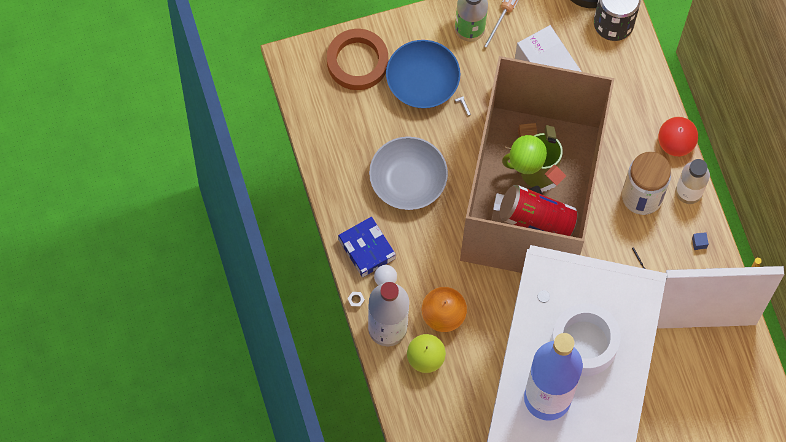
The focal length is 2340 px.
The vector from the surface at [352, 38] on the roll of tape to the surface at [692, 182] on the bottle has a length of 67 centimetres.
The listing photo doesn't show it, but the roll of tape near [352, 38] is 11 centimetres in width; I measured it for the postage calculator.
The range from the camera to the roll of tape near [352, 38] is 422 centimetres.
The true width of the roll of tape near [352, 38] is 11 centimetres.
